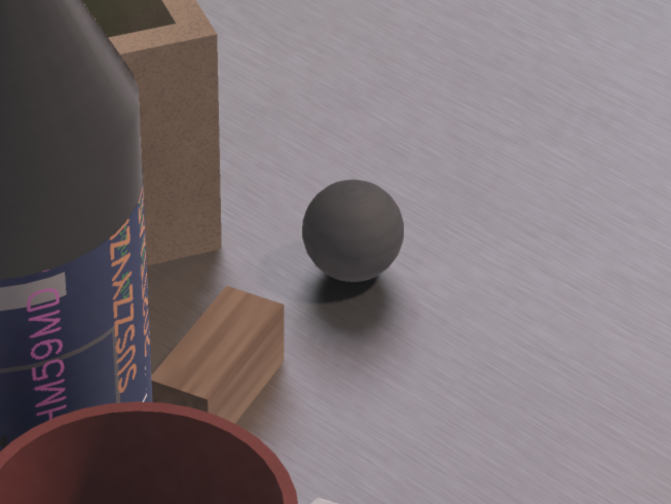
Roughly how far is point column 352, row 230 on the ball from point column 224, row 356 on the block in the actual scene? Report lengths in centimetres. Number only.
6.1

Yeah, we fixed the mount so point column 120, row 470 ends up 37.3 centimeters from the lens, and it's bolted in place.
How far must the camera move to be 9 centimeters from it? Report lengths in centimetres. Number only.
28.3

